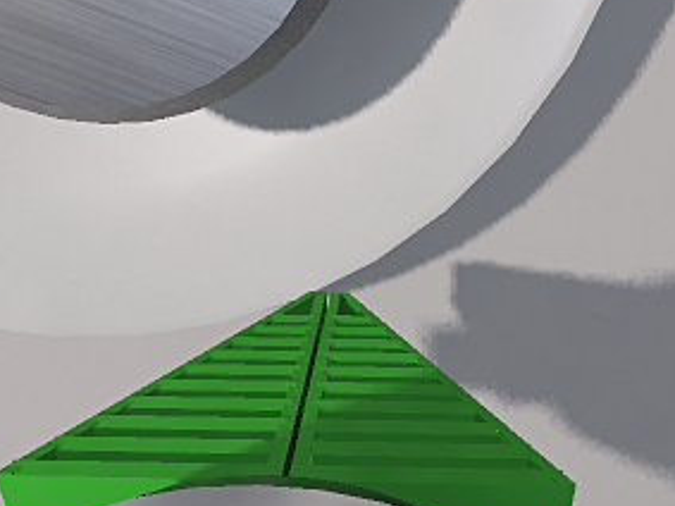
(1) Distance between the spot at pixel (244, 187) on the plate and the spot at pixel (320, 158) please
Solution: Looks like 0.7 inches.
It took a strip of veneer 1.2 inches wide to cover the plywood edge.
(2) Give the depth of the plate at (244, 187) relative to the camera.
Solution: The depth is 5.1 inches.
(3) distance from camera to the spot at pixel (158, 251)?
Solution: It's about 5.3 inches away.
